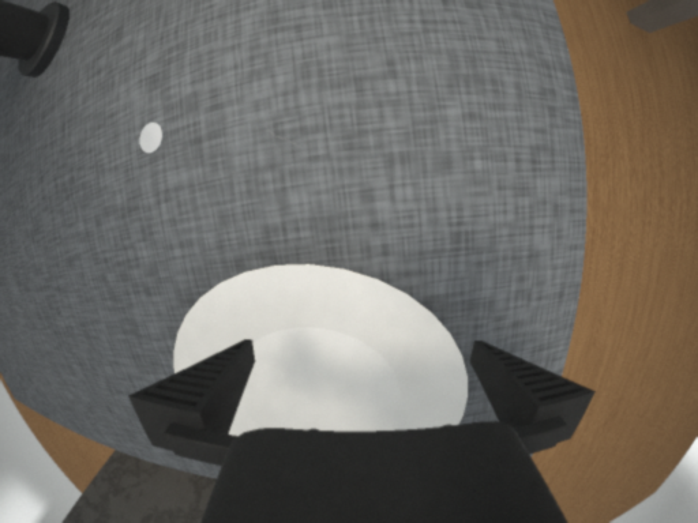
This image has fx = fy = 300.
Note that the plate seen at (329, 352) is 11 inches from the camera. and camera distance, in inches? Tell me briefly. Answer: 11 inches.
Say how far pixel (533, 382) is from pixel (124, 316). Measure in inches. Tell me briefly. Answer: 16.2 inches
